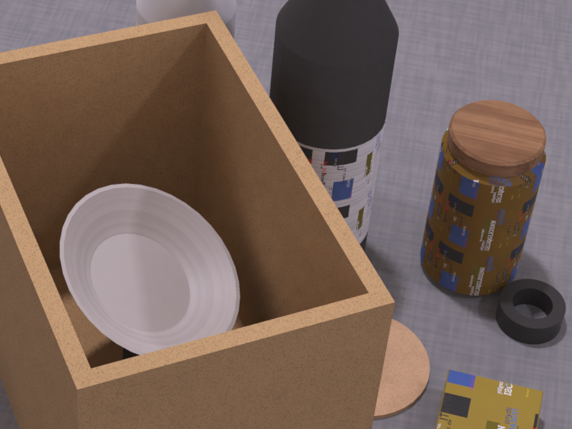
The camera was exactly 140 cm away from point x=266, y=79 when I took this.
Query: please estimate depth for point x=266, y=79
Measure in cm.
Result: It's 140 centimeters.
